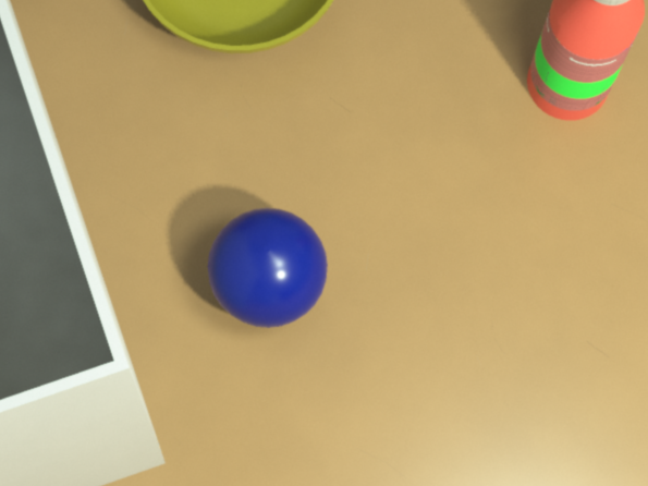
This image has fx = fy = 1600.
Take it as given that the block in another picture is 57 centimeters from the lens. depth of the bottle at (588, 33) 86 centimeters
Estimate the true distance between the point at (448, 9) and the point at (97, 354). 30 centimeters
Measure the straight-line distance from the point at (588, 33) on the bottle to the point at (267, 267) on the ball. 21.2 centimeters
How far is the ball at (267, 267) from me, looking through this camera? 85.9 centimeters
